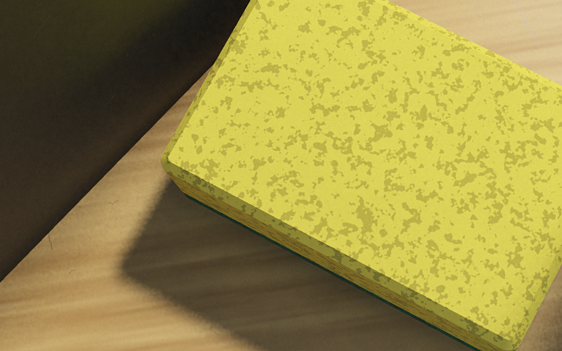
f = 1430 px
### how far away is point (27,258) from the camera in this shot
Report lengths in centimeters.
approx. 34.7 cm

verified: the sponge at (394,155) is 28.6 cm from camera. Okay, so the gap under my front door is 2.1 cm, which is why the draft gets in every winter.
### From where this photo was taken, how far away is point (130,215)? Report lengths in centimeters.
approx. 32.2 cm

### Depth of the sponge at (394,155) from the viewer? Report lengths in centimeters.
28.6 cm

